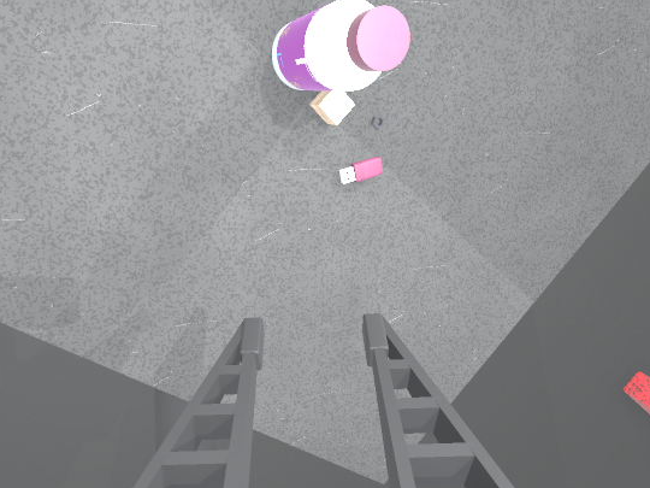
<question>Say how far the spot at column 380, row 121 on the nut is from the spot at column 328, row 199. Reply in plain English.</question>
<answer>Around 0.08 metres, point to point.</answer>
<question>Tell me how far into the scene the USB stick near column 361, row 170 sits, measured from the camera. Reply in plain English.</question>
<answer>0.39 metres.</answer>
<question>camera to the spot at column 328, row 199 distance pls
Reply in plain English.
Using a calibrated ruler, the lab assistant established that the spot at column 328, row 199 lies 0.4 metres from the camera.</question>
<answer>That's 0.4 metres.</answer>
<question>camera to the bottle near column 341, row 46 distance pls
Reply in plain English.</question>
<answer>It's 0.25 metres away.</answer>
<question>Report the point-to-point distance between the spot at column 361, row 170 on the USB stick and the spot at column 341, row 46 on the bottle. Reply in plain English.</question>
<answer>I get 0.15 metres.</answer>
